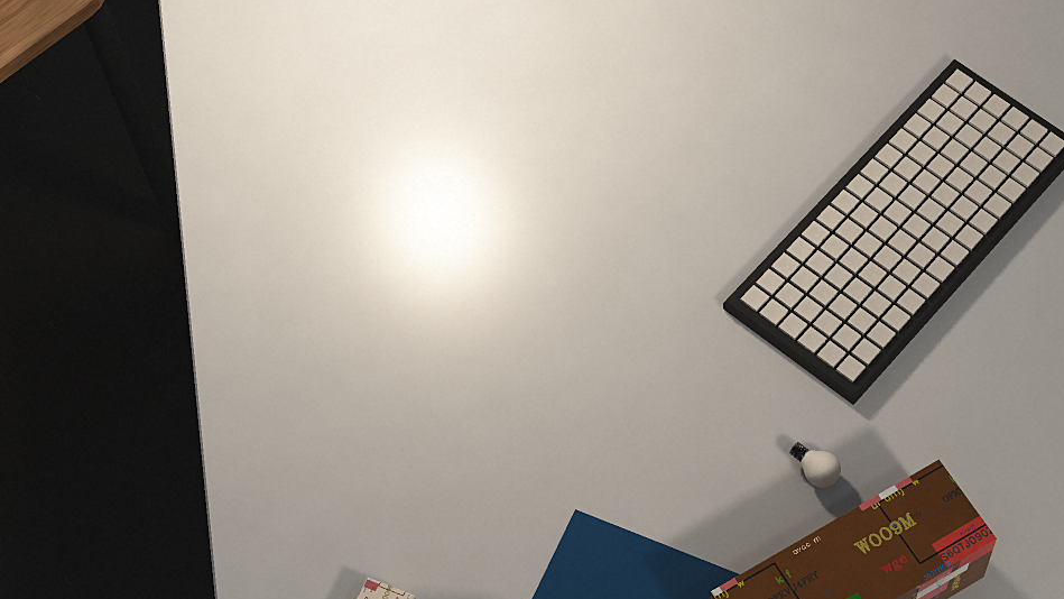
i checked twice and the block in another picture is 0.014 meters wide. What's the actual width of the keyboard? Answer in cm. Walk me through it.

Depth ≈ 175.9 cm
Opposite edges: (845, 175), (963, 281)
Size in pixels = √((963 − 845)² + (281 − 175)²) = 159 px
Focal length ≈ 2220 px
Real size = depth × size in pixels / focal length = 175.9 × 159 / 2220 = 12.6 cm
